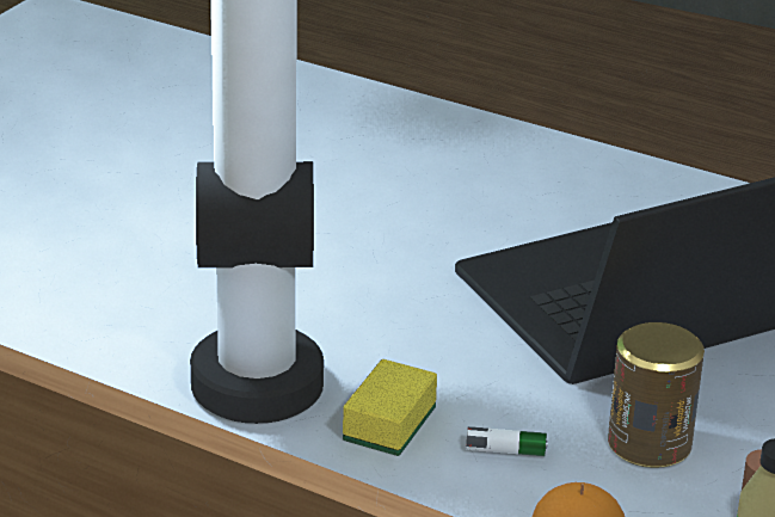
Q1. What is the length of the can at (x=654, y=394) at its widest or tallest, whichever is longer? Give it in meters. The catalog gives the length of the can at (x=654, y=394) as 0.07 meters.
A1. It's 0.07 meters long.

